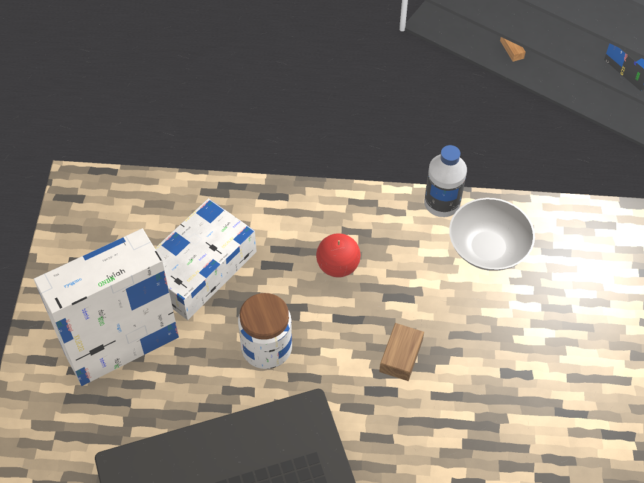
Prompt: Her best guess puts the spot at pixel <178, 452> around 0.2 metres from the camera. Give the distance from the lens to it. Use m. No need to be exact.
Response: Around 1.6 metres.

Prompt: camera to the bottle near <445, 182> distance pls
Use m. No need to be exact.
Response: Around 1.7 metres.

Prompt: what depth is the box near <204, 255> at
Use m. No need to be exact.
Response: Around 1.7 metres.

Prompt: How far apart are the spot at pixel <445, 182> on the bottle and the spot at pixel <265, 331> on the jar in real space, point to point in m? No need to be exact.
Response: Around 0.4 metres.

